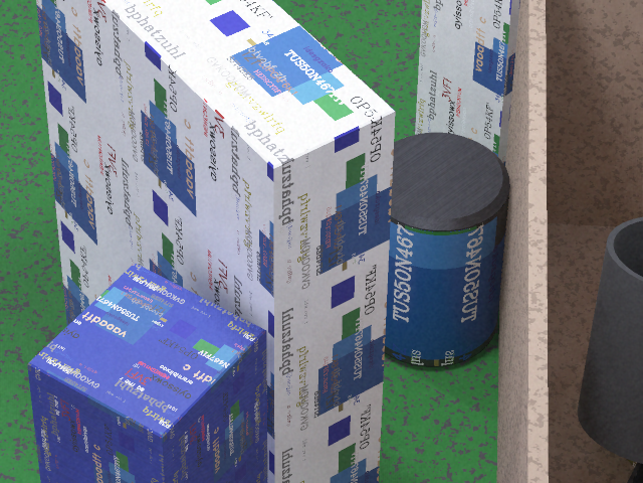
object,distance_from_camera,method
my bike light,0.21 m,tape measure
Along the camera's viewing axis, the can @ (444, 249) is 1.179 m out.
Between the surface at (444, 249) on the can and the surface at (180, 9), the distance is 0.238 m.
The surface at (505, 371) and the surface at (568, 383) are 0.09 m apart.
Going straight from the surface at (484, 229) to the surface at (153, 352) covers 0.249 m.
